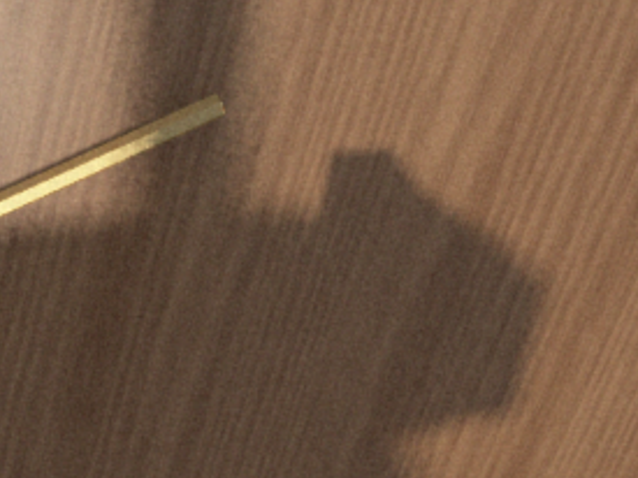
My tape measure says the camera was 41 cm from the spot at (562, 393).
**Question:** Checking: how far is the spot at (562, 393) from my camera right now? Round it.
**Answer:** No need to estimate: it's 41 cm.

